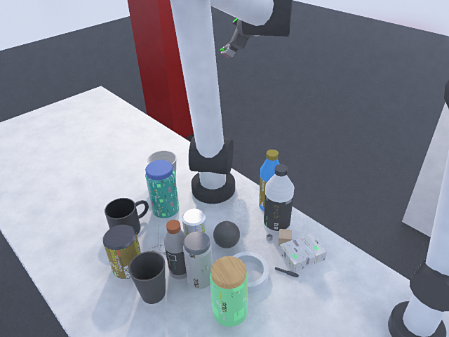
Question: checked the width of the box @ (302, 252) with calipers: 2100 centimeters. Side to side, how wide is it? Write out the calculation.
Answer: 2100 centimeters can't be right, so I'll go by the picture.
Depth ≈ 91.4 cm
Edges: (284, 259), (320, 245)
Size in pixels = √((320 - 284)² + (259 - 245)²) = 39 px
Focal length ≈ 390 px
Actual size = depth · size in pixels / focal length = 91.4 · 39 / 390 = 9.1 cm
